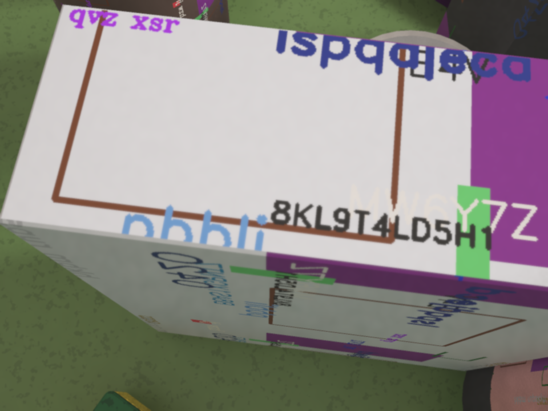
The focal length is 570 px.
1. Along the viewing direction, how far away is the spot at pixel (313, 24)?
37.3cm
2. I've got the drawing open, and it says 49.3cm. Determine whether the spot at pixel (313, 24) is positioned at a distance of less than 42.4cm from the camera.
No
